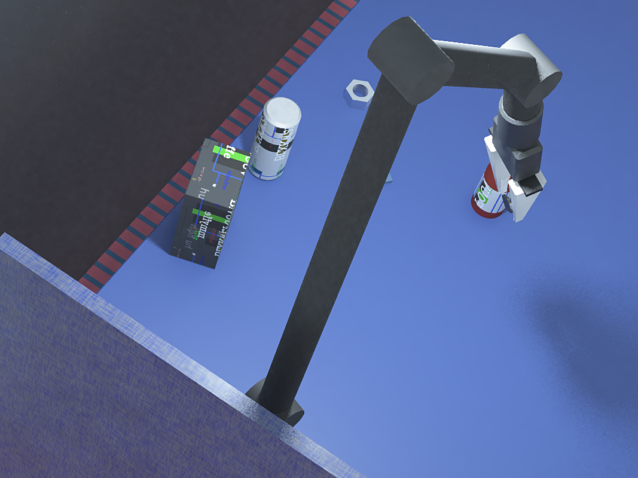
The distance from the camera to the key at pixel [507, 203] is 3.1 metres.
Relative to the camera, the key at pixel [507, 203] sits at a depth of 3.1 metres.
